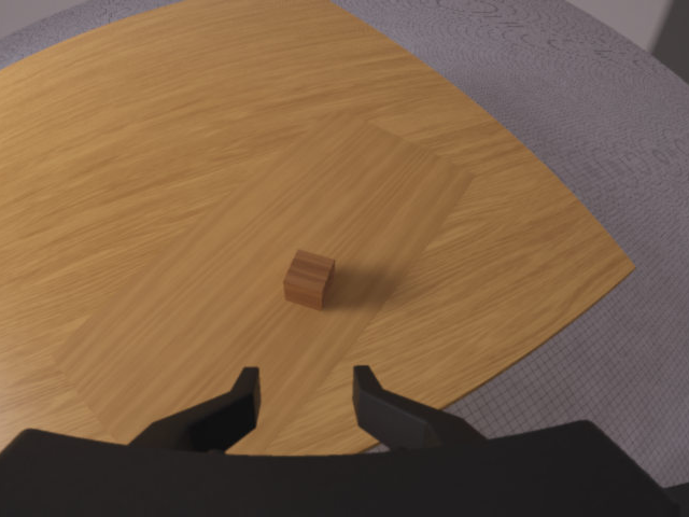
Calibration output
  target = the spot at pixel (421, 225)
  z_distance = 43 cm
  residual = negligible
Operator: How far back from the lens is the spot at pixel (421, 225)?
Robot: 43 cm
